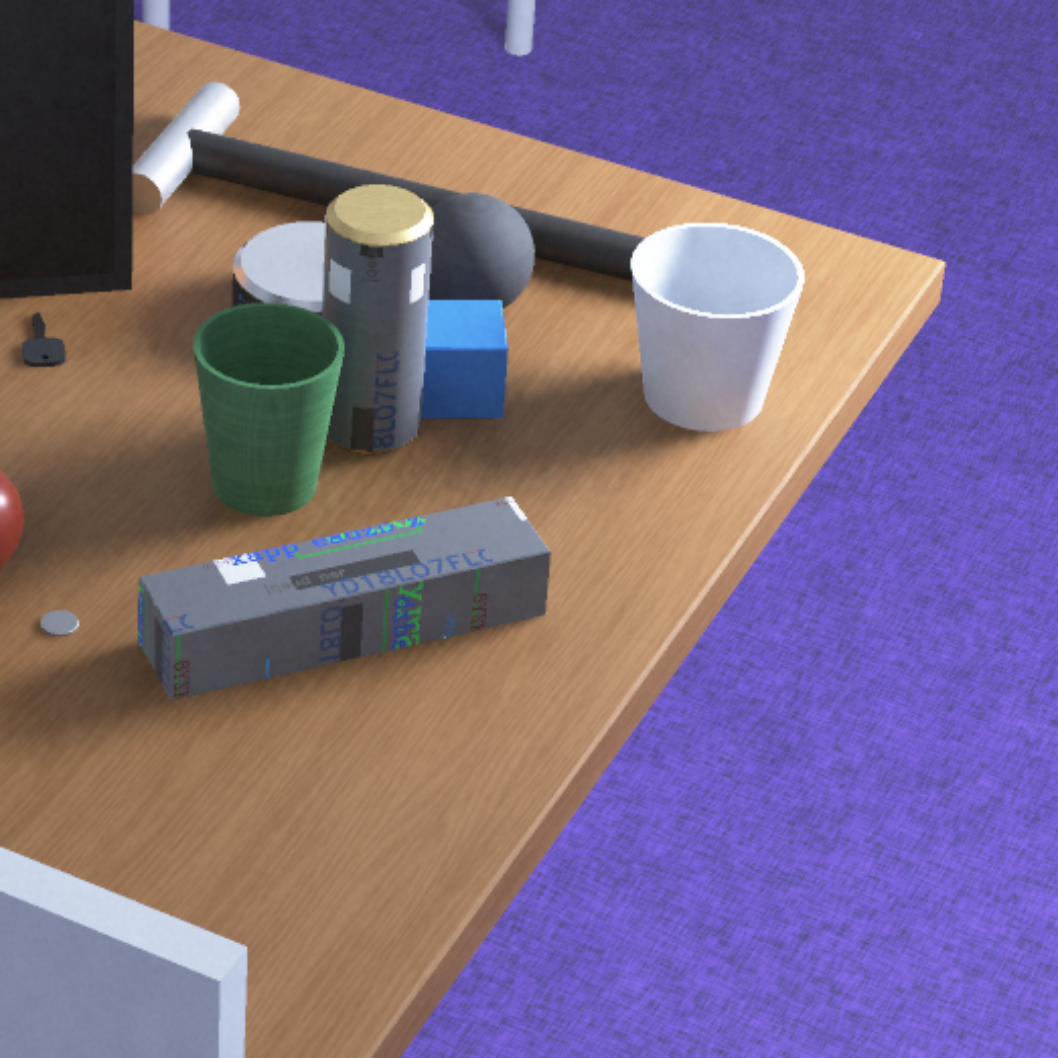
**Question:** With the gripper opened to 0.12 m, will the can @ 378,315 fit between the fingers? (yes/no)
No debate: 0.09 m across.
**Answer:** yes

